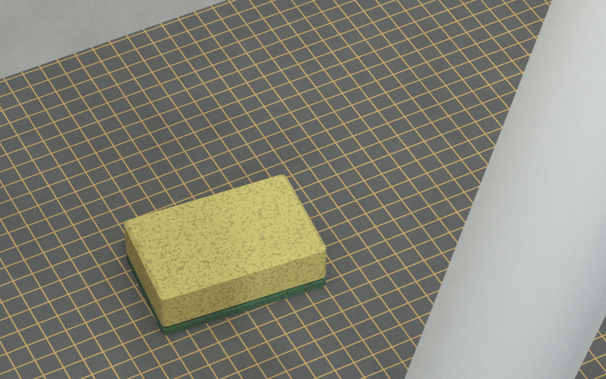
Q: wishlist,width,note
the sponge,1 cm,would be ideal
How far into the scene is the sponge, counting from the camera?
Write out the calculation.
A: Physical span ≈ 6.5 cm
Edge pixels: (208, 196), (244, 311)
Span in pixels = √((244 - 208)² + (311 - 196)²) = 121 px
Focal length ≈ 2320 px
Depth = focal length · physical span / span in pixels = 2320 · 6.5 / 121 = 124.6 cm
